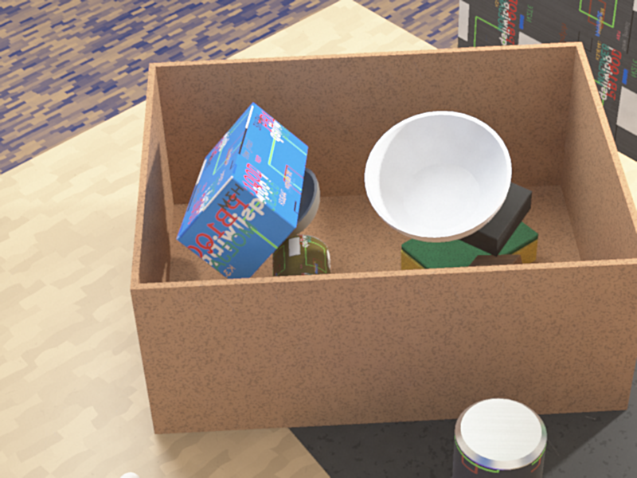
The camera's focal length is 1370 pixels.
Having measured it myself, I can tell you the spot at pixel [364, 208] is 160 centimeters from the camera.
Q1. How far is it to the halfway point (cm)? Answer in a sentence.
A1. It works out to 80 centimeters.

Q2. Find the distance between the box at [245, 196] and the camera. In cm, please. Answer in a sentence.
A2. The distance from the camera to the box at [245, 196] is 125 centimeters.

